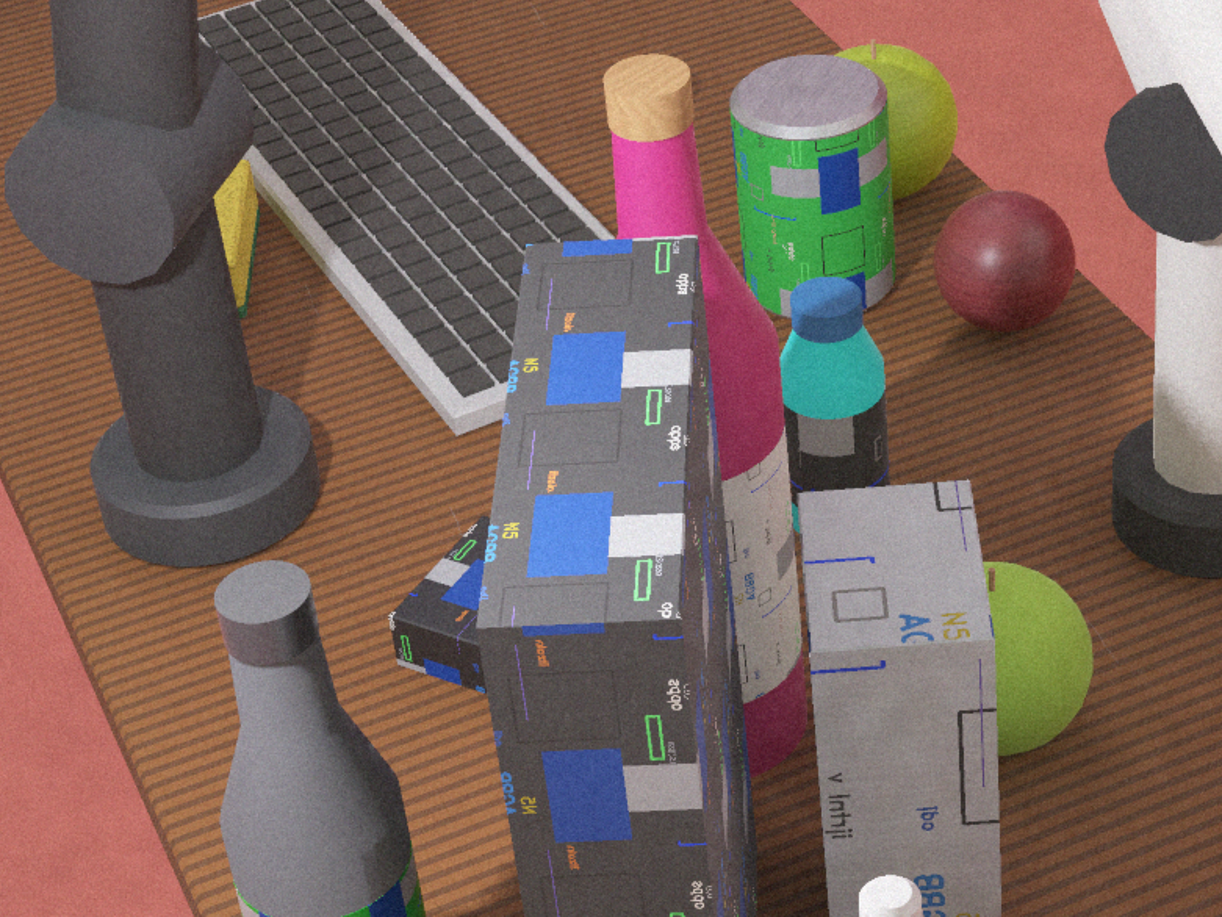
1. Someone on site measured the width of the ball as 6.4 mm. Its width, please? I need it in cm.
It looks closer to 6.4 cm, so I'd double-check that 6.4 mm.
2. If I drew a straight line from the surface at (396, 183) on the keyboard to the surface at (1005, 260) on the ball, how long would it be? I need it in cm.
34.2 cm
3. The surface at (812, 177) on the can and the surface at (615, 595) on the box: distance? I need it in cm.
56.2 cm
